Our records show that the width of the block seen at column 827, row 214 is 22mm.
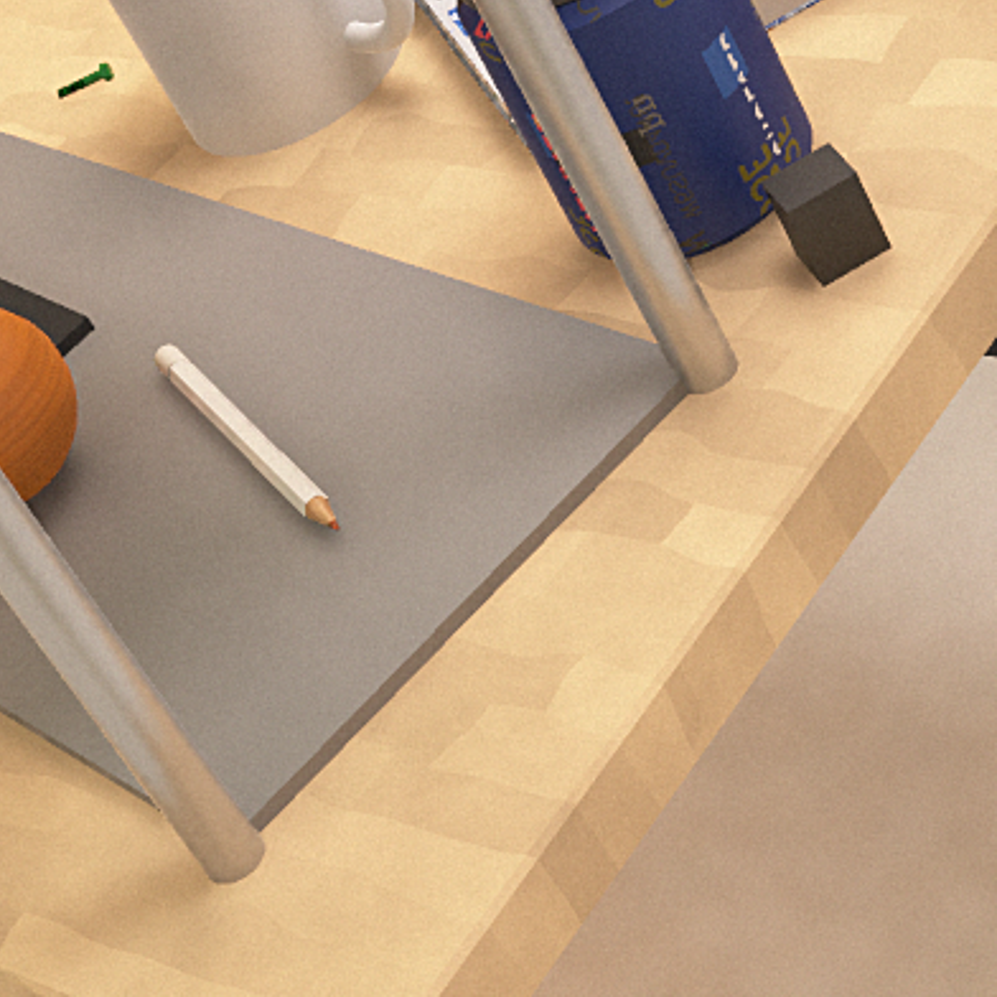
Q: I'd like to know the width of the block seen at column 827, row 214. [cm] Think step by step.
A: Real size ≈ 2.2 cm (from the question)
So the width is 2.2 cm.
